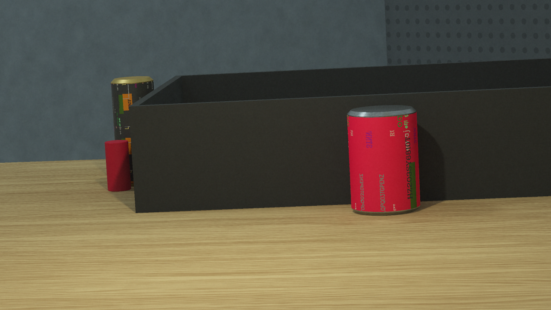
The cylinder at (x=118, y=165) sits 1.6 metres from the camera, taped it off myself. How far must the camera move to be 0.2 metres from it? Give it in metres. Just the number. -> 1.4
